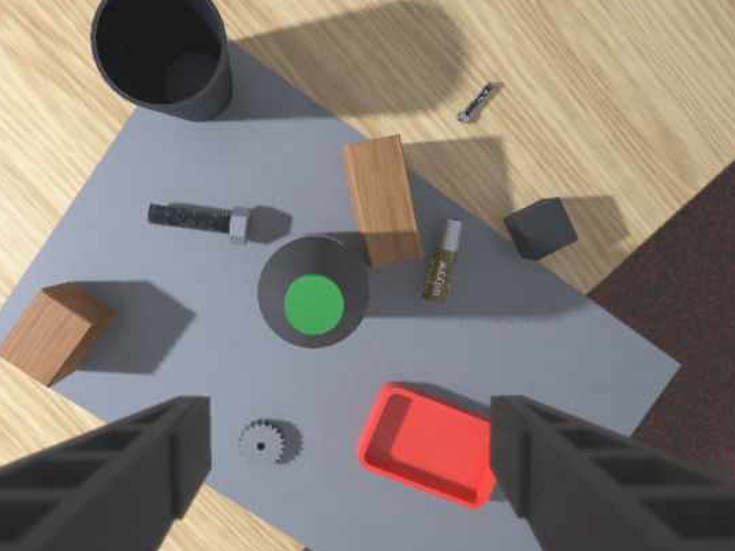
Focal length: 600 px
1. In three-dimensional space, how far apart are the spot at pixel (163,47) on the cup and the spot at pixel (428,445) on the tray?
about 0.363 m
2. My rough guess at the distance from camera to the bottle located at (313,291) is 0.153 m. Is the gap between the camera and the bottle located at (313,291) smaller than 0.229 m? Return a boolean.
false
